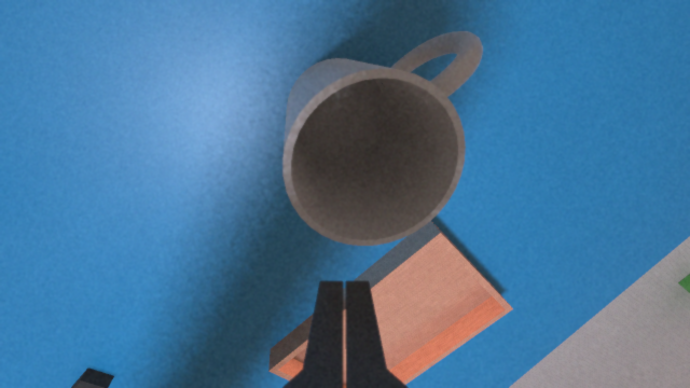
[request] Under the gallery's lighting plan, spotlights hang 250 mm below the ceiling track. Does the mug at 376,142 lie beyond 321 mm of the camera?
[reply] No.
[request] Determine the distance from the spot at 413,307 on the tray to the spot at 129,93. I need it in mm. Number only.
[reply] 297
